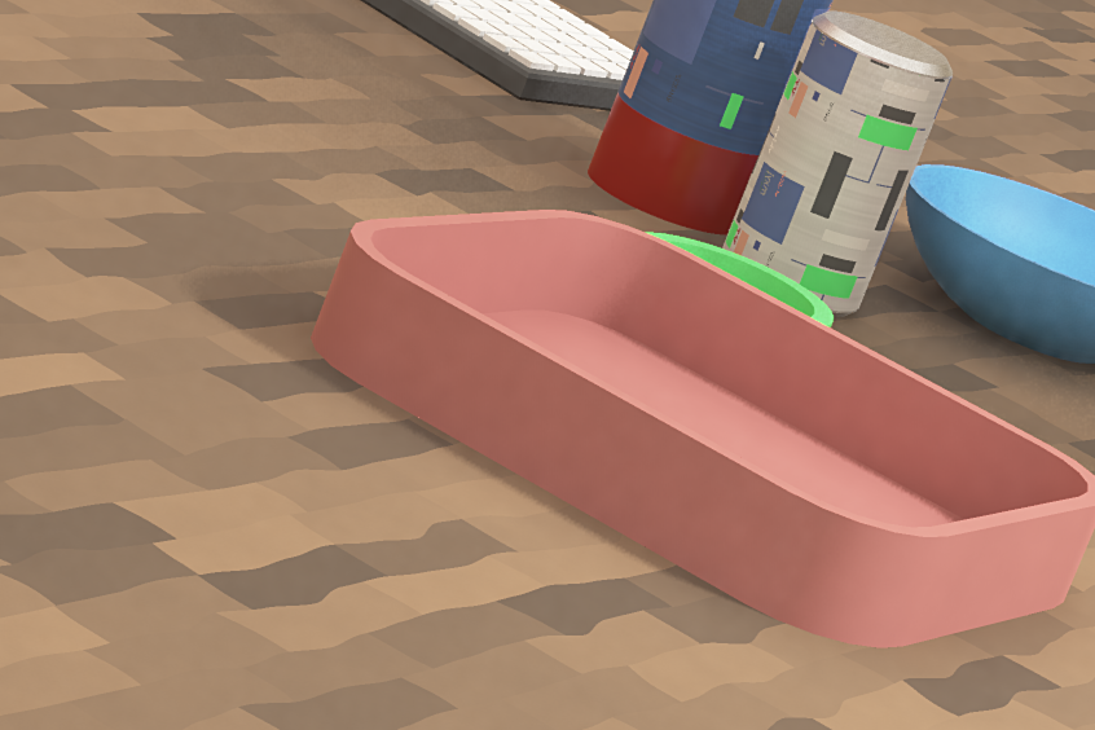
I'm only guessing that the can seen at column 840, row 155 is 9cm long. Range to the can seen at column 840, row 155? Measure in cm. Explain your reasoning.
True size ≈ 11.8 cm
Opposite edges: (789, 277), (890, 27)
Size in pixels = √((890 - 789)² + (277 - 27)²) = 270 px
Focal length ≈ 4620 px
Distance from the camera = focal length × true size / size in pixels = 4620 × 11.8 / 270 = 201.9 cm
